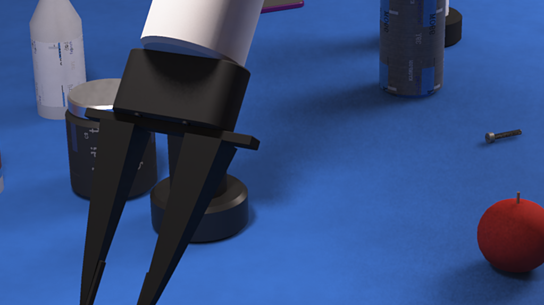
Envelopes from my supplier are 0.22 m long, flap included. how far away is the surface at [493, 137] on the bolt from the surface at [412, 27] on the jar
approximately 0.167 m

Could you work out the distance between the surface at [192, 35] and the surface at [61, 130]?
approximately 0.717 m

